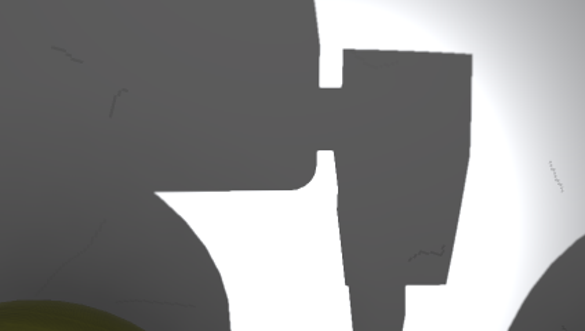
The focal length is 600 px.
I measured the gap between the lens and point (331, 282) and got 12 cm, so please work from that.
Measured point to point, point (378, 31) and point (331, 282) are 5 cm apart.
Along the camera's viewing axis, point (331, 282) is 12 cm out.
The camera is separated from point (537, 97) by 10 cm.
